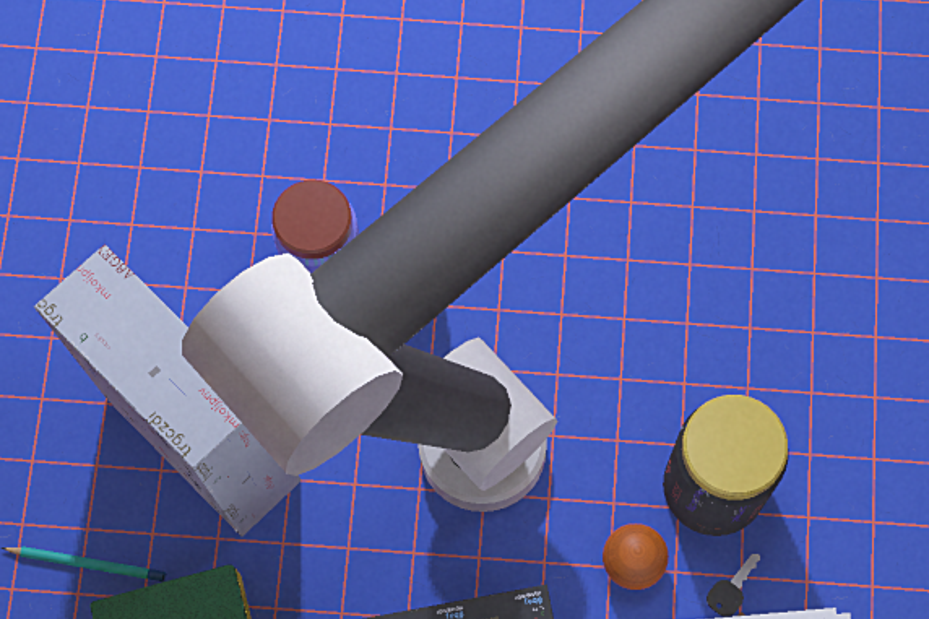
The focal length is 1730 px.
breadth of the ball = 1.9 inches
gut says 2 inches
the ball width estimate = 1.9 inches
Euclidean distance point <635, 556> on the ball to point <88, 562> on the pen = 15.7 inches
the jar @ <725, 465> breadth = 2.9 inches
